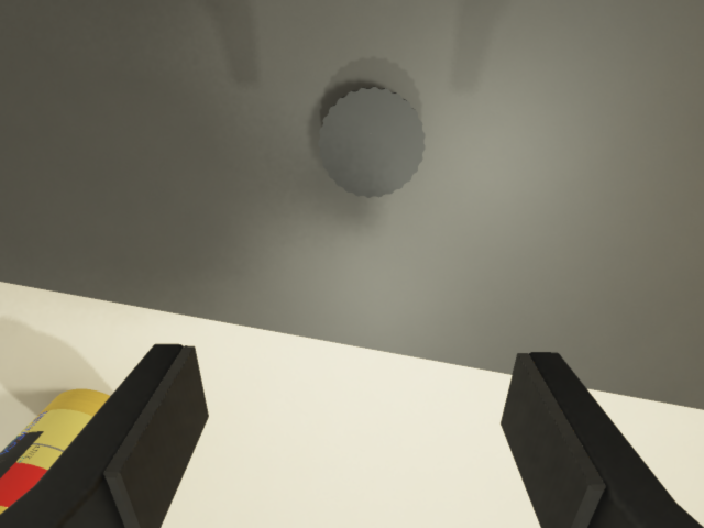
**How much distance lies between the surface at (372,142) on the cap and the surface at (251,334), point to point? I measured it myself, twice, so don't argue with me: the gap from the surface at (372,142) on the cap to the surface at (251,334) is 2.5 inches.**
You said it's 2.5 inches.

